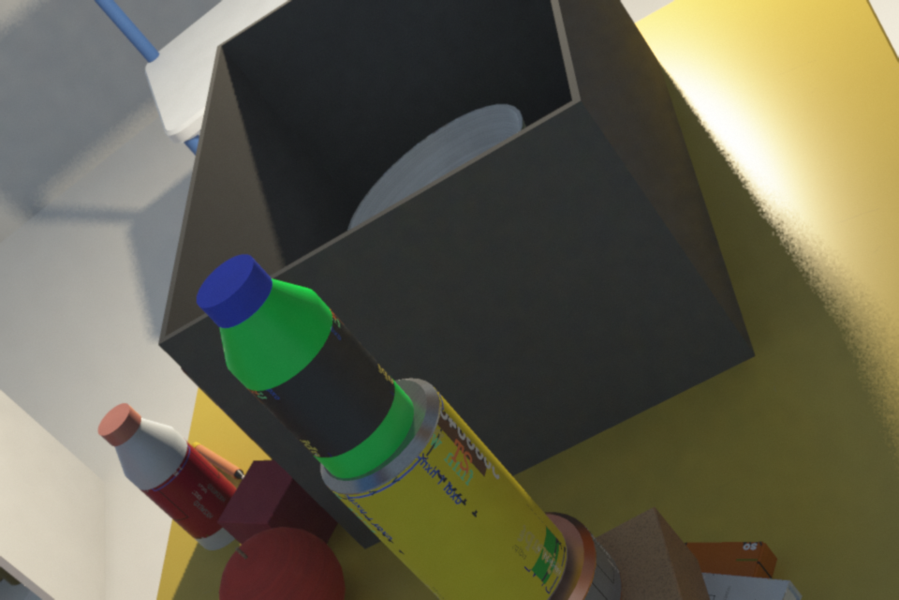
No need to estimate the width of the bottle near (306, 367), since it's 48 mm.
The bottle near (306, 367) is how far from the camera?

609 mm

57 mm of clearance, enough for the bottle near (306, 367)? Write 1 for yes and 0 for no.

1

